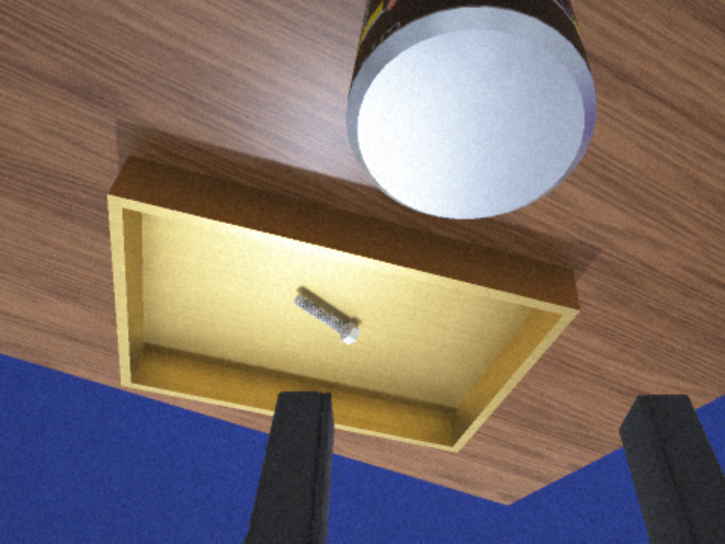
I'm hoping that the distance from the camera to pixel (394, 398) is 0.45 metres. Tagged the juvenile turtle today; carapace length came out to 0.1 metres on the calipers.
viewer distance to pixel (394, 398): 0.503 metres.
